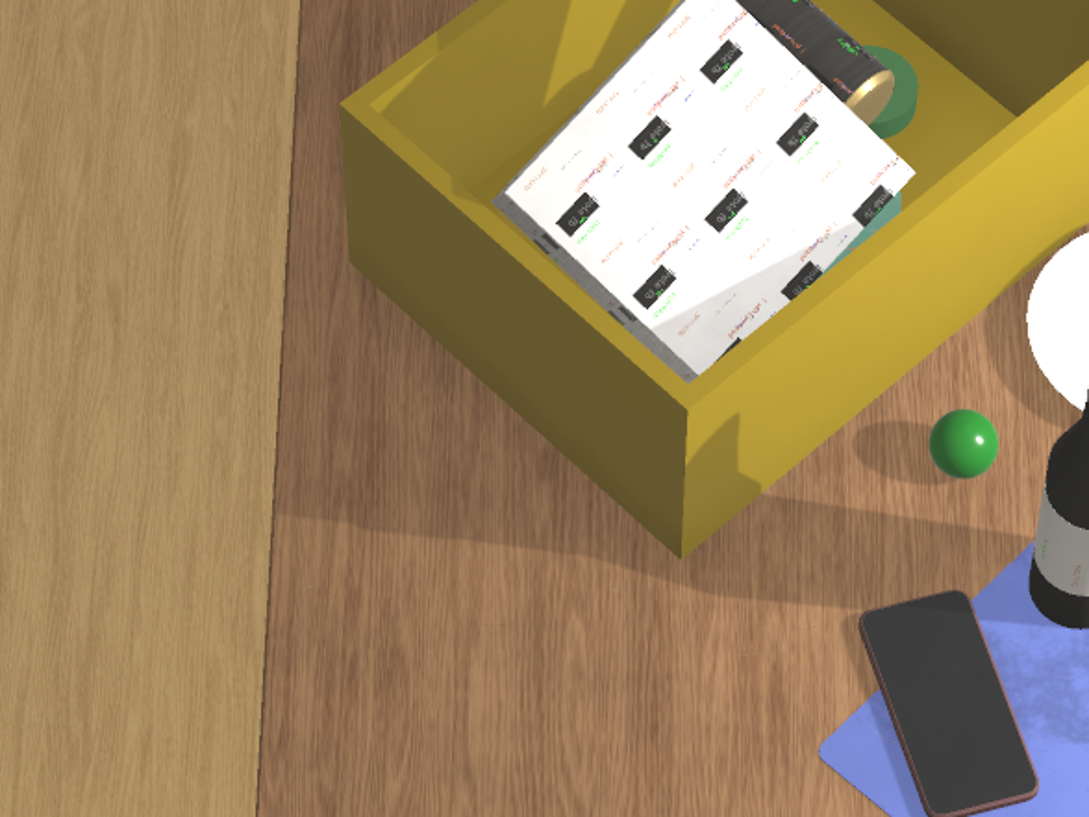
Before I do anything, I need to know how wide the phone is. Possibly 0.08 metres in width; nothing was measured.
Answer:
About 0.07 metres.
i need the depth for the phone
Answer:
About 2.76 metres.
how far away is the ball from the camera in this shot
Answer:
About 2.83 metres.
